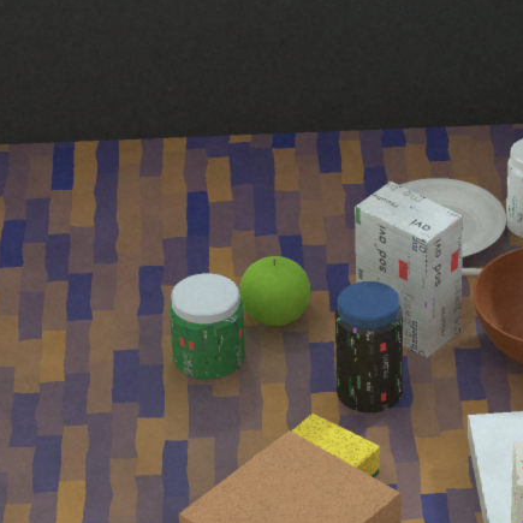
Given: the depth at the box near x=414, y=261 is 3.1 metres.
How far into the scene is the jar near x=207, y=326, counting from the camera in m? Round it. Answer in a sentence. The distance from the camera to the jar near x=207, y=326 is 3.1 metres.
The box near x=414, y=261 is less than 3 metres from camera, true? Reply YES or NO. NO.
